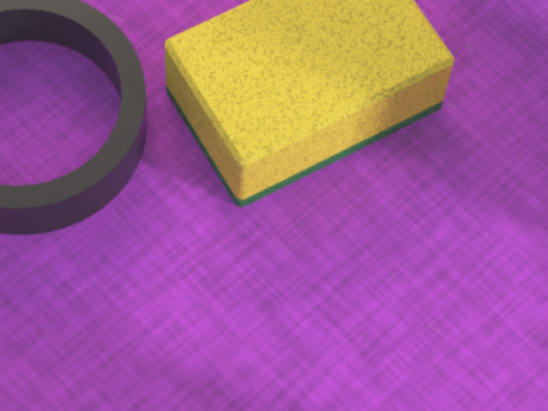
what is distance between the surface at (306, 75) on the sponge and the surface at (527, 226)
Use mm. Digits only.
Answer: 104
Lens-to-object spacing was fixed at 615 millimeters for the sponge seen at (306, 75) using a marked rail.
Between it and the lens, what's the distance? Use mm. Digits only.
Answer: 615
